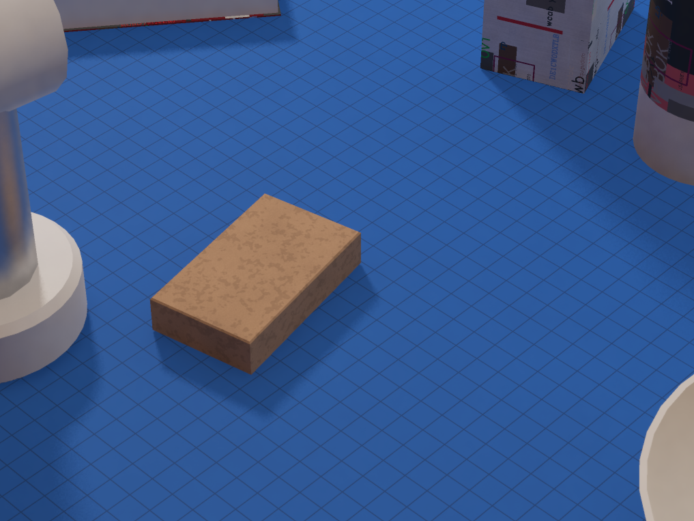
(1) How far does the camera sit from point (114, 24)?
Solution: 1.094 meters
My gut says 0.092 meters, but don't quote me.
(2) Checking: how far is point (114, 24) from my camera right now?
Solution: 1.094 meters
